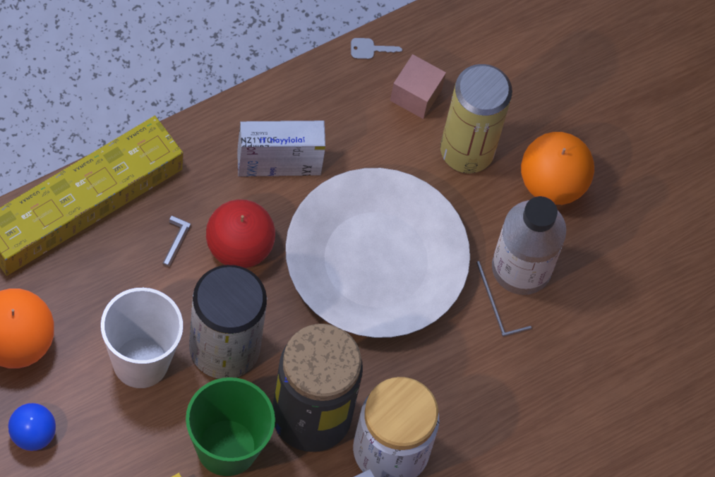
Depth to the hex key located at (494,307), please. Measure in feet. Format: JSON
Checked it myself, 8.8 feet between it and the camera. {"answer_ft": 8.8}
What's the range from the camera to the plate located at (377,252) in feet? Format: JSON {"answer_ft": 8.8}
